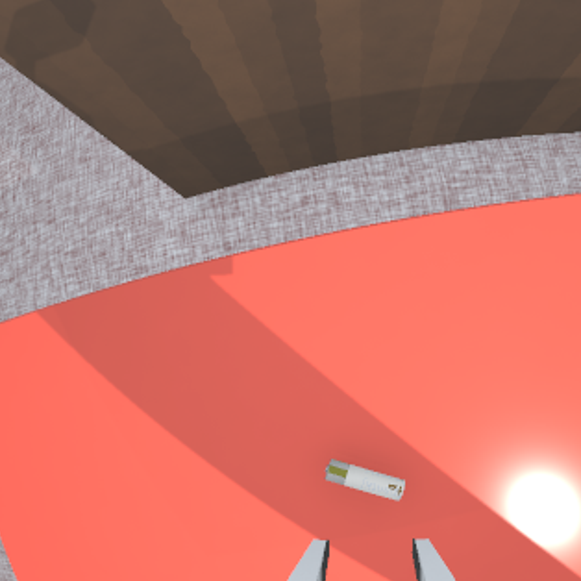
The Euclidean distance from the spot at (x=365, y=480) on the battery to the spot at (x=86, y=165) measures 1.224 metres.
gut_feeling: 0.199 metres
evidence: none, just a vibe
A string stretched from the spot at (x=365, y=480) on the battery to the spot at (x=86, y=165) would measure 1.224 metres.
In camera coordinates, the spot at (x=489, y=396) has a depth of 0.269 metres.
